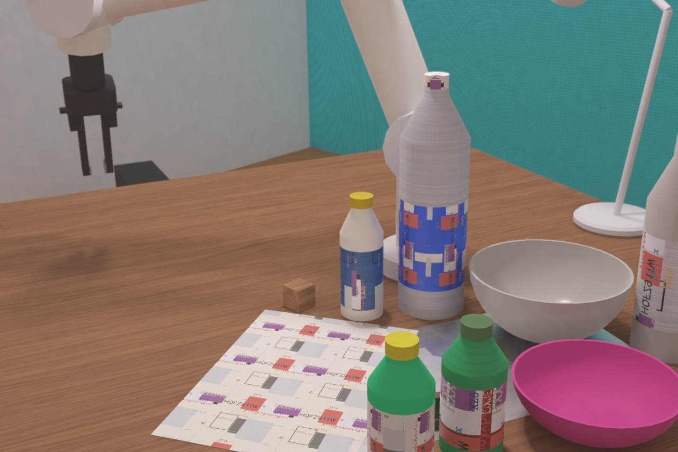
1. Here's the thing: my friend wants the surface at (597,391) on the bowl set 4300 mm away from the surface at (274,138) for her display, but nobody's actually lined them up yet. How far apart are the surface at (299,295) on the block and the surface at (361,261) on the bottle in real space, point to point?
105 mm
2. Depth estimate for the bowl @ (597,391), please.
883 mm
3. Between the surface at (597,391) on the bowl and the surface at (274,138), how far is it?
4122 mm
